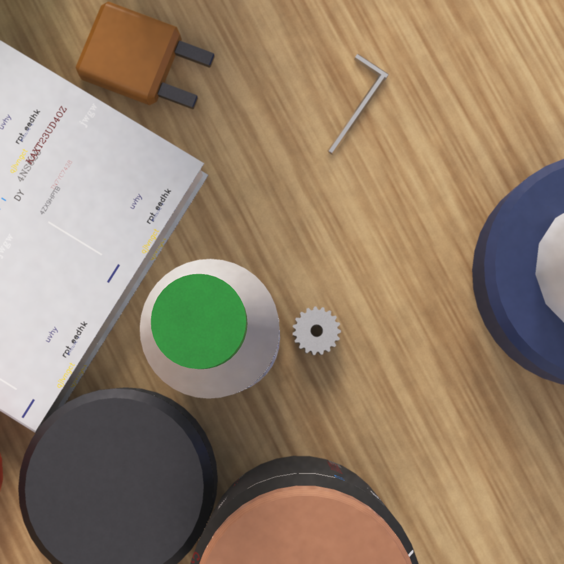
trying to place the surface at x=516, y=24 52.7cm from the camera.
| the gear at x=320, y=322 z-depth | 43.7cm |
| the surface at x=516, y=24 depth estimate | 46.7cm |
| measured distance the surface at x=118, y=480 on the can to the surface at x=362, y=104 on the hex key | 20.9cm |
